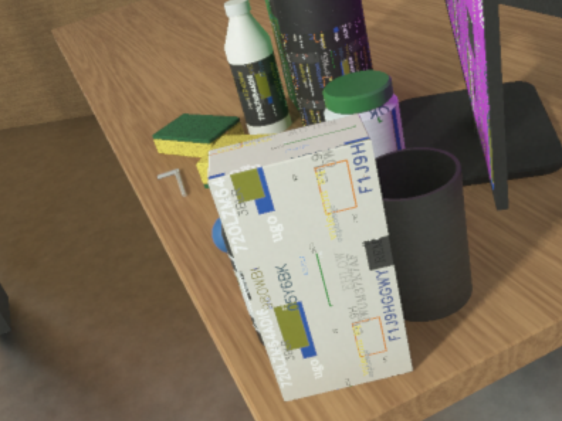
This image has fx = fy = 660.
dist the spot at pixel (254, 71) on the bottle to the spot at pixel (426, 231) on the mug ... 43 centimetres
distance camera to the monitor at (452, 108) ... 78.1 centimetres
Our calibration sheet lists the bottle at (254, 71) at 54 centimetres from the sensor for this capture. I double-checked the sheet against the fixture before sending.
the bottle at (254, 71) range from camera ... 54 centimetres
